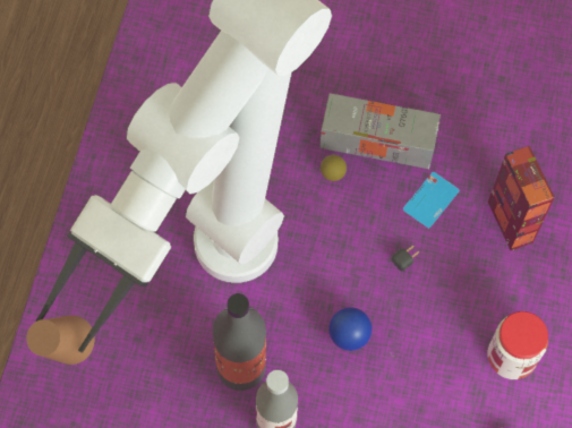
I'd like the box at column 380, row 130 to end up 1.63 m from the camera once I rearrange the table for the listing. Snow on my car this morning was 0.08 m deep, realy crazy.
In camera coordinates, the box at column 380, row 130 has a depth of 2.32 m.
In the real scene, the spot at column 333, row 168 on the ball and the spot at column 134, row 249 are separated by 0.52 m, point to point.
